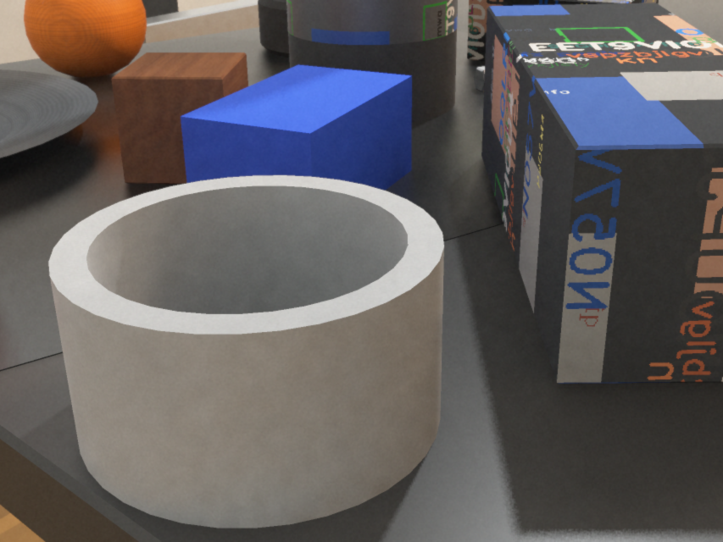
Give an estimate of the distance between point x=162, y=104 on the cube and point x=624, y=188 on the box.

21.9 centimetres

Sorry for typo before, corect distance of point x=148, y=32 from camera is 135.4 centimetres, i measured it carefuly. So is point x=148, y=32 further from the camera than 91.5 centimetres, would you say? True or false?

True

